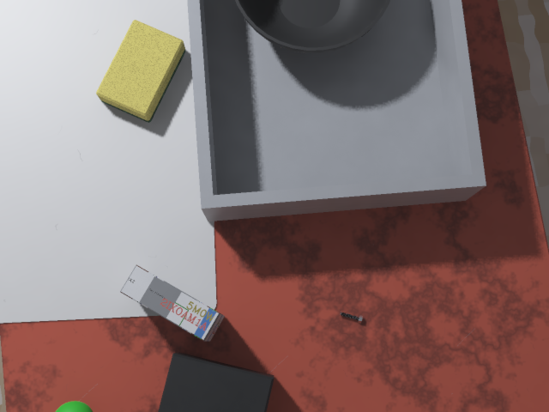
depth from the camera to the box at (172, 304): 67.6 cm
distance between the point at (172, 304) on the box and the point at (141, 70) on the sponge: 24.3 cm
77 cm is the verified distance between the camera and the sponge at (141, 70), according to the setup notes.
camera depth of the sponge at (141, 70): 77 cm
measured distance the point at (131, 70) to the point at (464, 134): 33.3 cm
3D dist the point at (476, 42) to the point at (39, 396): 57 cm
